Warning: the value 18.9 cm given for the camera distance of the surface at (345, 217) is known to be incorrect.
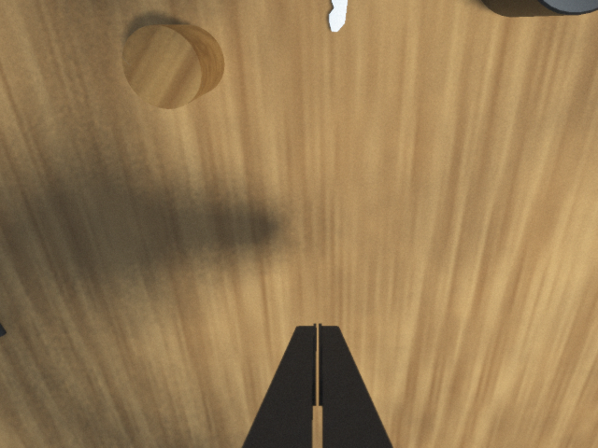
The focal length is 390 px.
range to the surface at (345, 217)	17 cm.
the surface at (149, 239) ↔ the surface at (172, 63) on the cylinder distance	8.9 cm.
